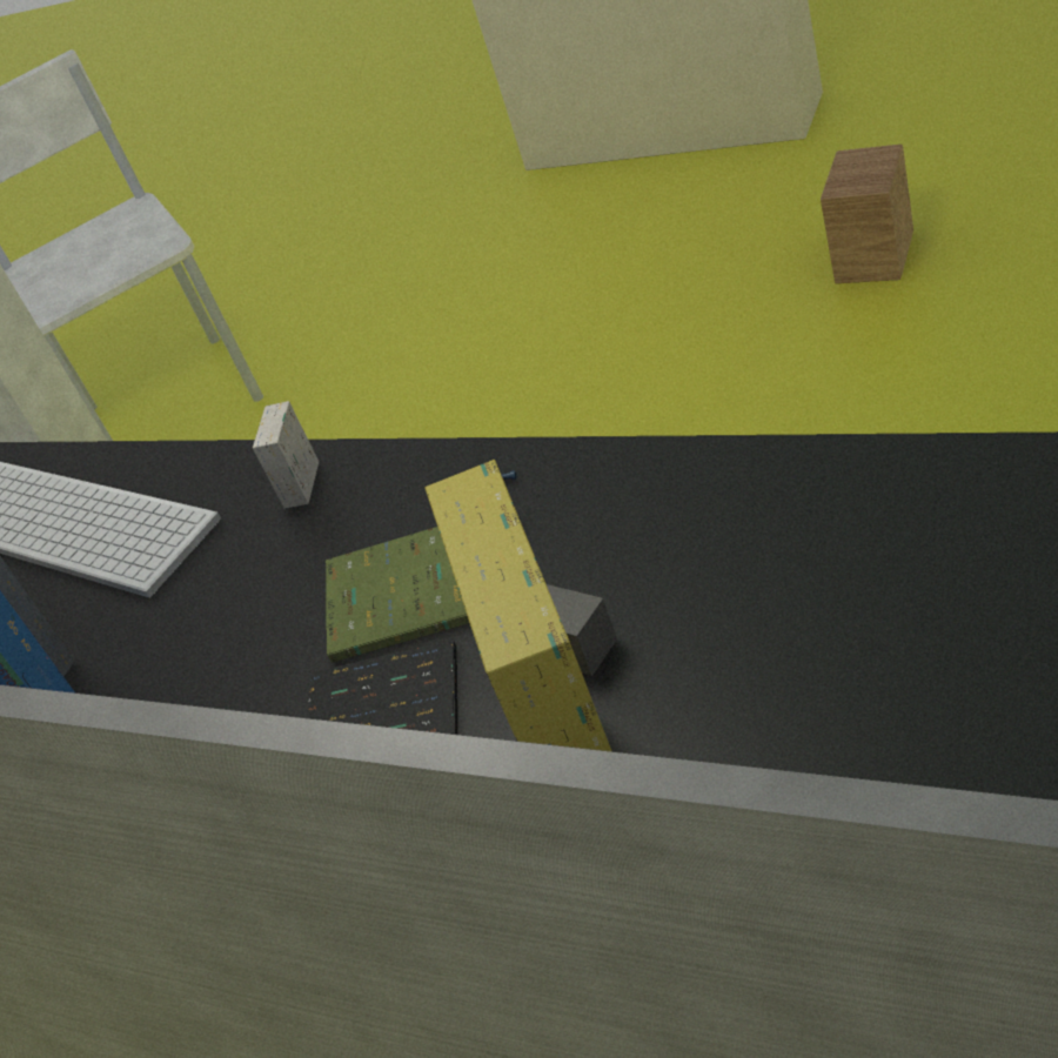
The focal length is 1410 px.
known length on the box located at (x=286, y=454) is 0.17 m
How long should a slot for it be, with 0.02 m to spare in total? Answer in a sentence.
That would be 0.19 m.
